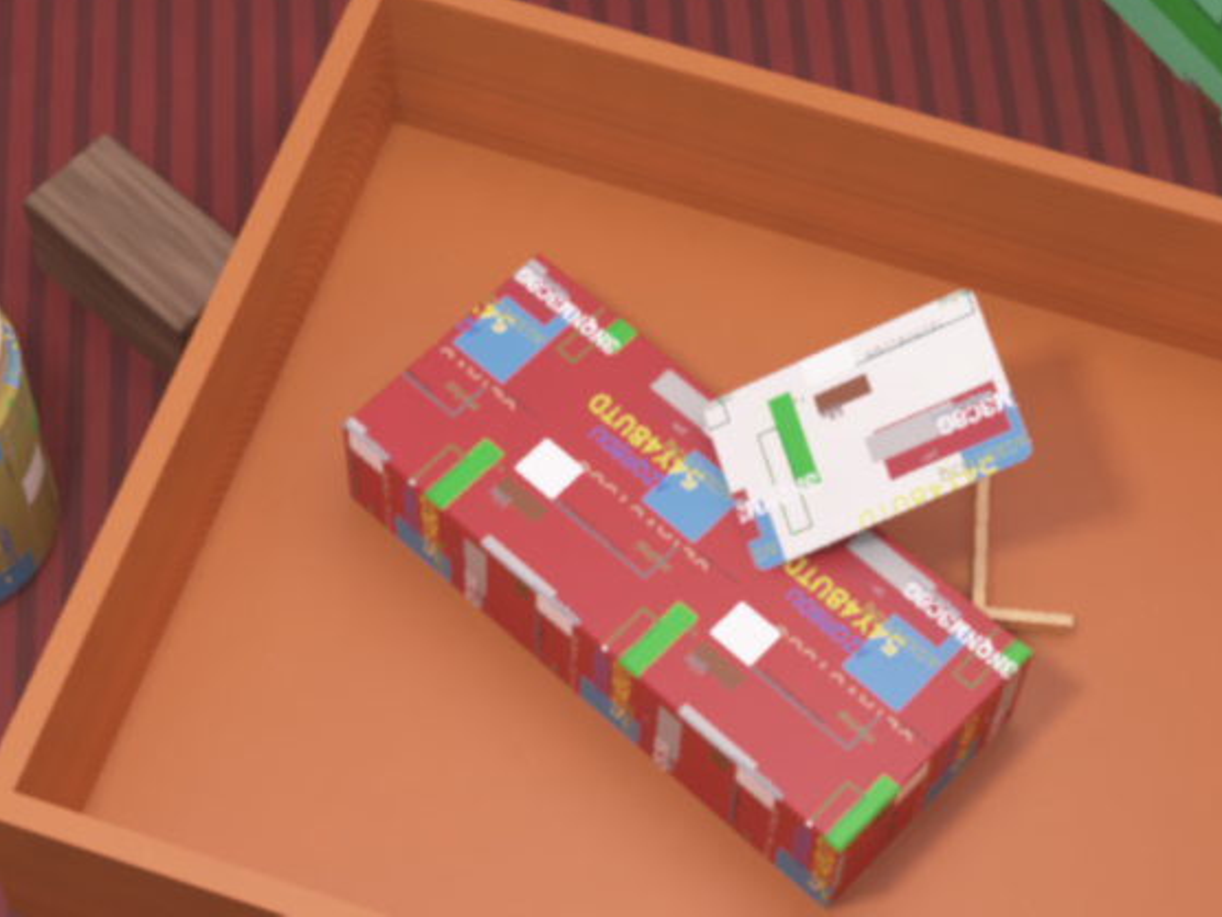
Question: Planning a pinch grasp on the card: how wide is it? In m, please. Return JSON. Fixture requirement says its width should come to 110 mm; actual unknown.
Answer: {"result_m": 0.052}

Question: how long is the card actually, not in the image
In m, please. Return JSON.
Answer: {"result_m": 0.085}

